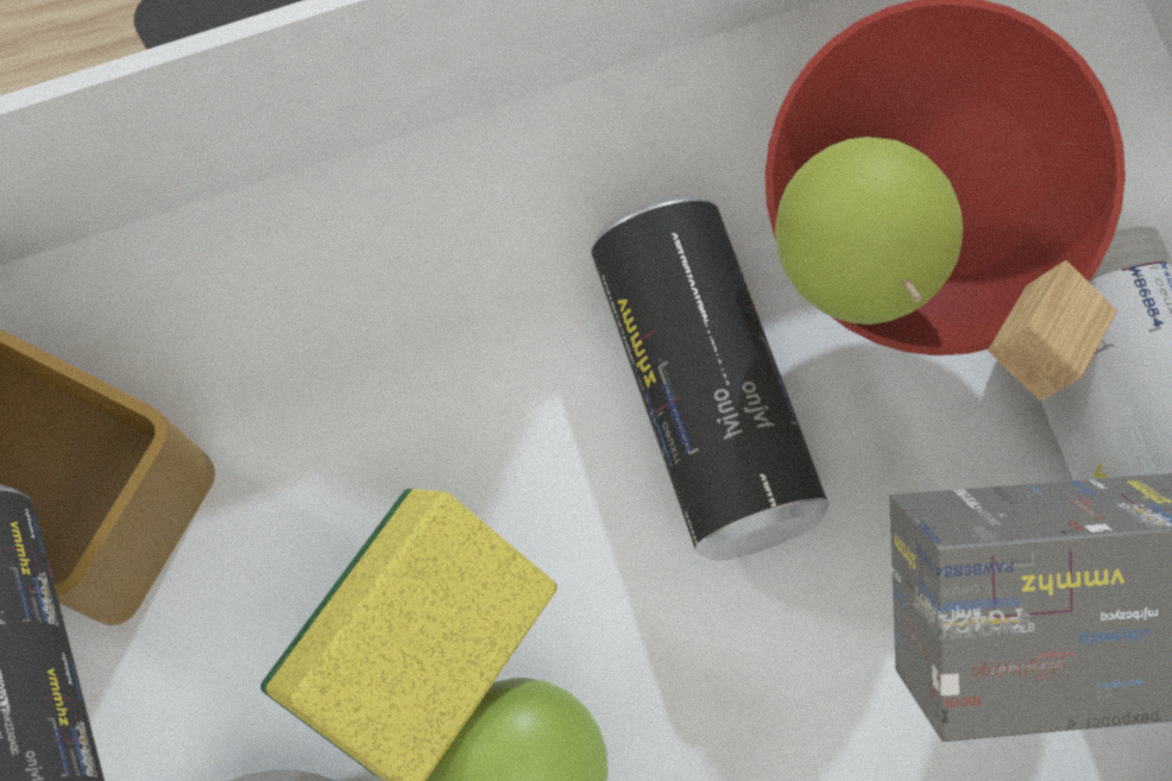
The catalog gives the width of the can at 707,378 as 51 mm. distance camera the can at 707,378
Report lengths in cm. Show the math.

Physical size = 5.1 cm, as given
Edges: (642, 399), (770, 351)
Size in pixels = √((770 - 642)² + (399 - 351)²) = 137 px
Focal length ≈ 1910 px
Distance = focal length × physical size / size in pixels = 1910 × 5.1 / 137 = 71.1 cm
